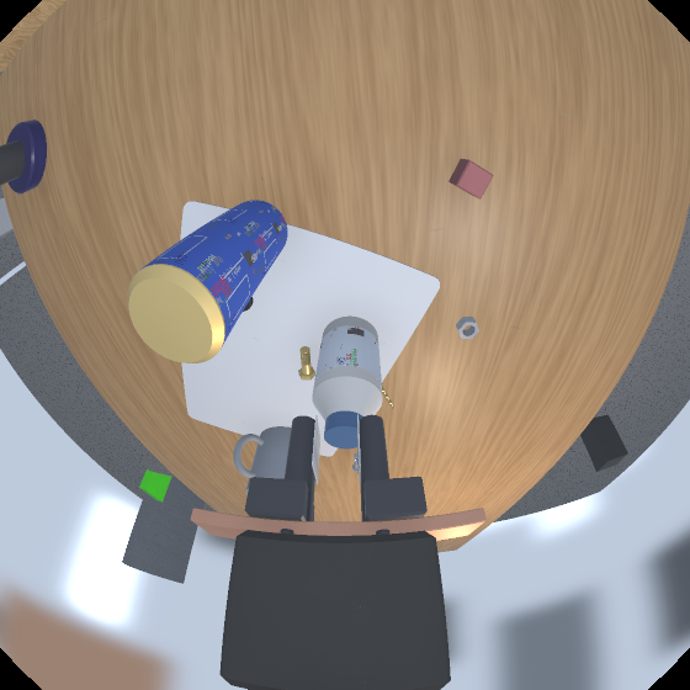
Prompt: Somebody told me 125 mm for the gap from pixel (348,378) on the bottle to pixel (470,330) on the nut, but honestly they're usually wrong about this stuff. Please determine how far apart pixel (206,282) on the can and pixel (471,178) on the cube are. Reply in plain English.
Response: Going straight from pixel (206,282) on the can to pixel (471,178) on the cube covers 177 mm.

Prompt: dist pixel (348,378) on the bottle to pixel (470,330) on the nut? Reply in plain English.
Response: Going straight from pixel (348,378) on the bottle to pixel (470,330) on the nut covers 140 mm.

